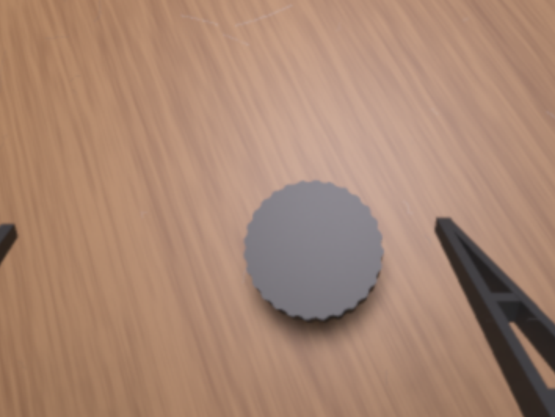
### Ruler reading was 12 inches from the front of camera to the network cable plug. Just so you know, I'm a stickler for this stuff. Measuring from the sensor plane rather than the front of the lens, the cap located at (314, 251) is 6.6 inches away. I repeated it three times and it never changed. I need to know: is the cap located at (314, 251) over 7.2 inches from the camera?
No.

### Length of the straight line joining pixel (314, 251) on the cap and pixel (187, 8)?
Roughly 4.8 inches.

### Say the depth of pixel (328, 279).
Roughly 6.5 inches.

